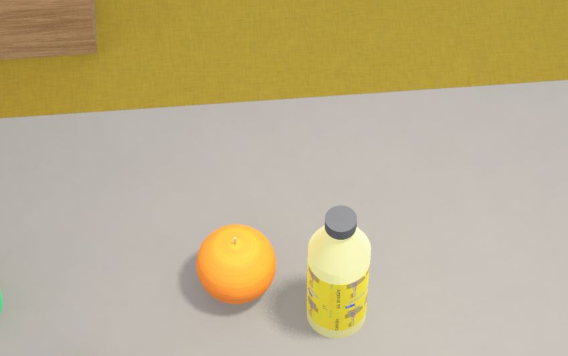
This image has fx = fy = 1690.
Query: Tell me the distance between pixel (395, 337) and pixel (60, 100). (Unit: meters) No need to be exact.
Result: 1.4
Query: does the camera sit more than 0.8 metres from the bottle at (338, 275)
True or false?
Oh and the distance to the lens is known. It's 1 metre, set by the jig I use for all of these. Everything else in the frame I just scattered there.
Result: true
